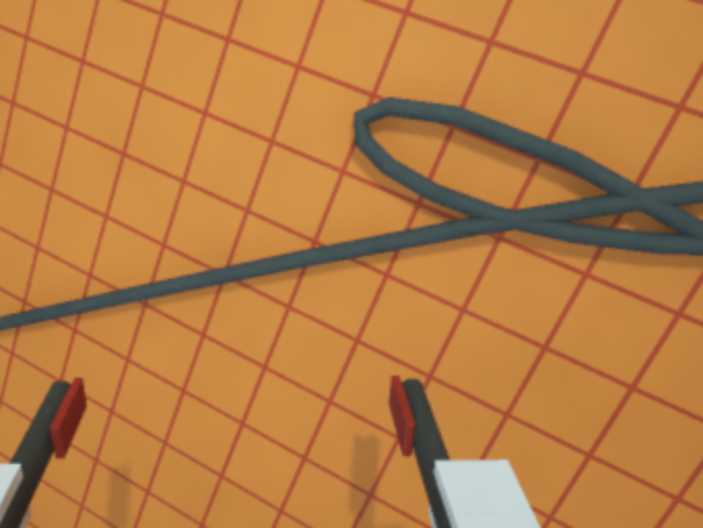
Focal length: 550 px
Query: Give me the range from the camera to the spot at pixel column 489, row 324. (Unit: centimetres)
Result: 20.2
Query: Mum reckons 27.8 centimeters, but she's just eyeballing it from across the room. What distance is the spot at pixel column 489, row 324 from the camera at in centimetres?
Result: 20.2
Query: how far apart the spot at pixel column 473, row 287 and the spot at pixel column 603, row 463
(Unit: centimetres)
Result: 7.2
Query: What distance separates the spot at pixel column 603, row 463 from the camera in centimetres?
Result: 20.9
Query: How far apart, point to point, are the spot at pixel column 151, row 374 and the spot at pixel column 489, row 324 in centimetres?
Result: 14
